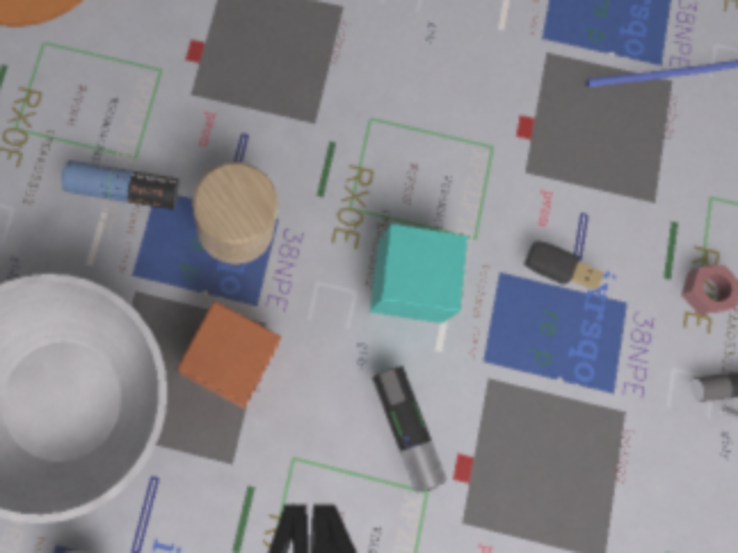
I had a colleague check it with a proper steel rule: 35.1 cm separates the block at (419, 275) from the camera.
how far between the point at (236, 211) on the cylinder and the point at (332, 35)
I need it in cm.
roughly 11.5 cm

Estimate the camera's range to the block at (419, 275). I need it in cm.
35.1 cm

